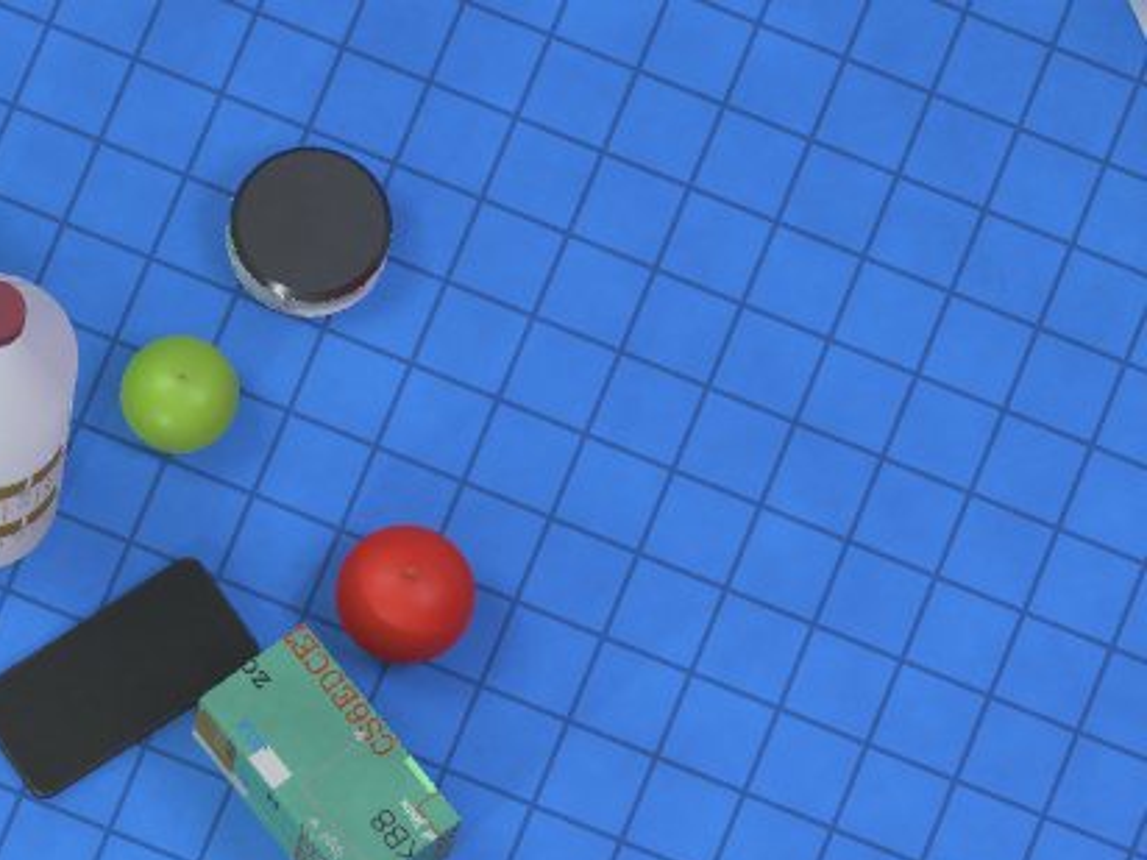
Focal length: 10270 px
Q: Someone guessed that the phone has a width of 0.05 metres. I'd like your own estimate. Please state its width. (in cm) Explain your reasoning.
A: Depth ≈ 531.6 cm
Edges: (82, 624), (151, 732)
Apparent size = √((151 - 82)² + (732 - 624)²) = 128 px
Physical size = depth · apparent size / focal length = 531.6 · 128 / 10270 = 6.6 cm
